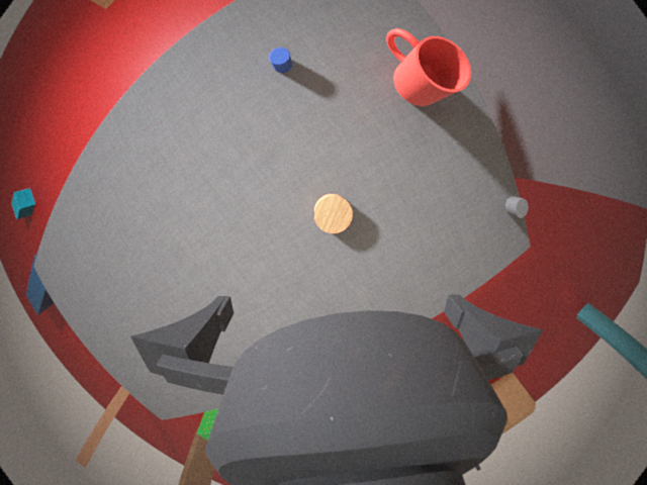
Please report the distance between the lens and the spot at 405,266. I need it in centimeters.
That's 35.6 cm.
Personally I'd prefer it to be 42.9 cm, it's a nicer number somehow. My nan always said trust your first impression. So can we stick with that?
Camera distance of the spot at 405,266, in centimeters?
35.6 cm or so.
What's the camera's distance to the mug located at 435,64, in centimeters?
Roughly 24.5 cm.
